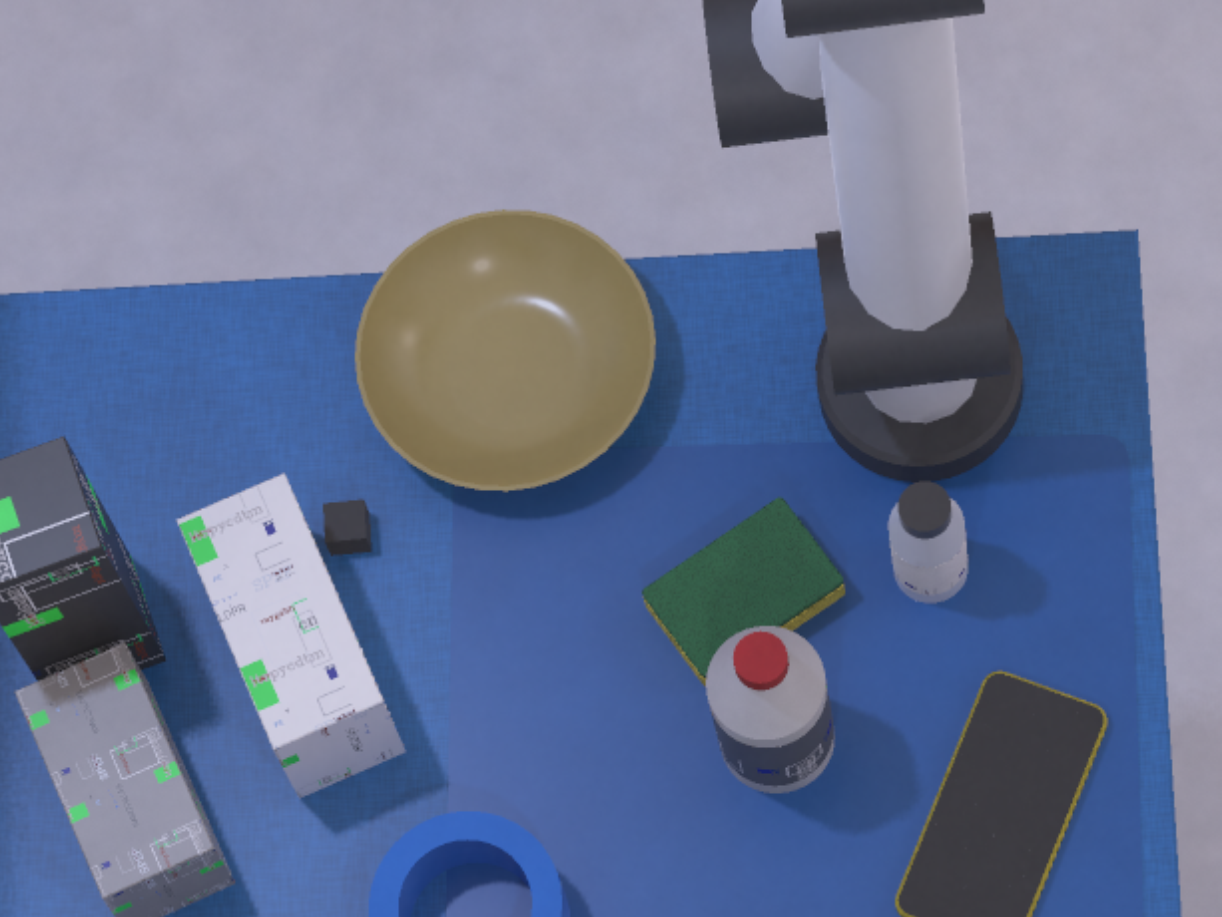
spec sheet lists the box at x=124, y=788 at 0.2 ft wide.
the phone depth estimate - 8.1 ft.
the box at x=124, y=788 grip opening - 0.2 ft.
